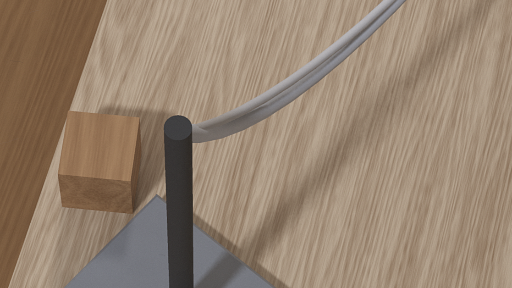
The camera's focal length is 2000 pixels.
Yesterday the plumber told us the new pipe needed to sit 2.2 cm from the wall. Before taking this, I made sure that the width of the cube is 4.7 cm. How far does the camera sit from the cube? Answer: approximately 112.6 cm
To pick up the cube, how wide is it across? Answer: 4.7 cm
